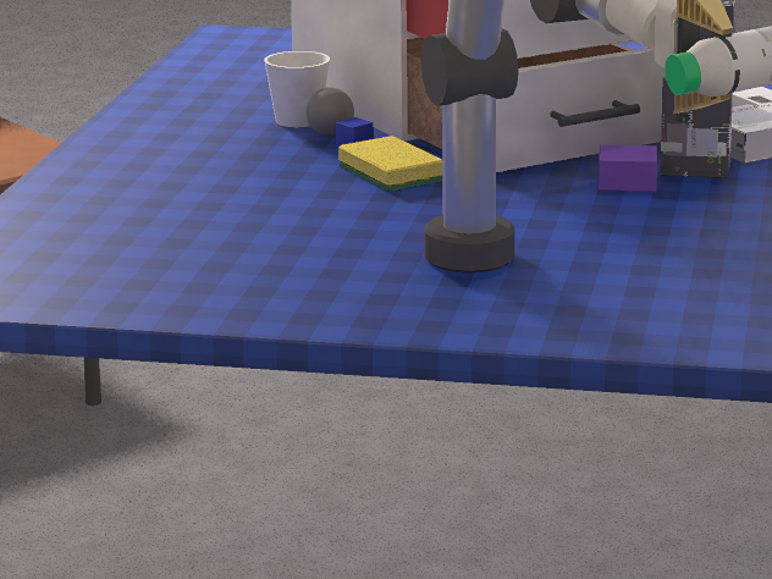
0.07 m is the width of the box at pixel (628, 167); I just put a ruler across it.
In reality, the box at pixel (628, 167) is 0.07 m wide.
